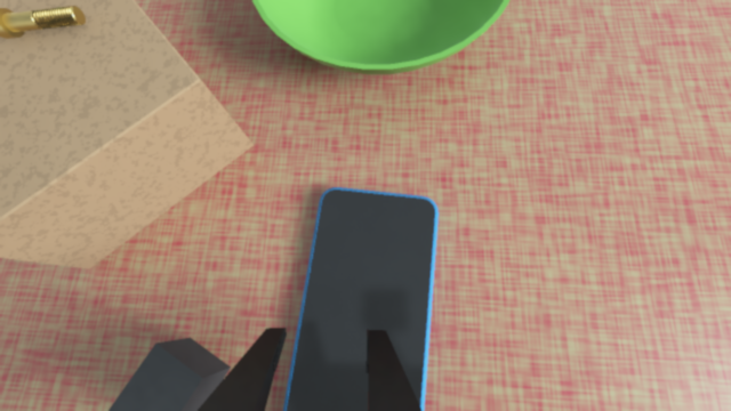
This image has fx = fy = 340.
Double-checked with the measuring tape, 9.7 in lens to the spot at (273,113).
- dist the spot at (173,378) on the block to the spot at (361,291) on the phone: 4.1 in
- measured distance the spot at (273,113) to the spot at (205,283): 4.9 in
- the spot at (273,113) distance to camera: 9.7 in
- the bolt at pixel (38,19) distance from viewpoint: 6.8 in
